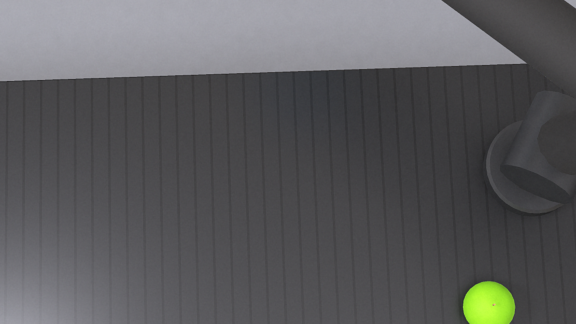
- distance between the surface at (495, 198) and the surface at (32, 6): 1.32 m
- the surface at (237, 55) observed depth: 2.56 m
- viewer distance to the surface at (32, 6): 2.58 m
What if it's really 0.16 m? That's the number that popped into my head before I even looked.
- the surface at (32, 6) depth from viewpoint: 2.58 m
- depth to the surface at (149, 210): 1.62 m
